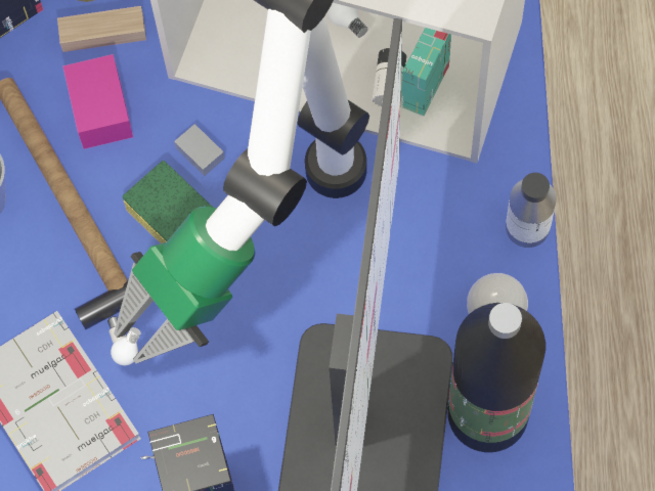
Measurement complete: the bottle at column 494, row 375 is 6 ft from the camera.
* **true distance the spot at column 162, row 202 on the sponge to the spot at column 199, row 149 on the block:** 0.3 ft.
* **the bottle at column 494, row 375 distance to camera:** 6 ft.
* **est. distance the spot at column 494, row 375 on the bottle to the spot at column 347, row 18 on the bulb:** 1.9 ft.
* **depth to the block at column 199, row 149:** 7.1 ft.
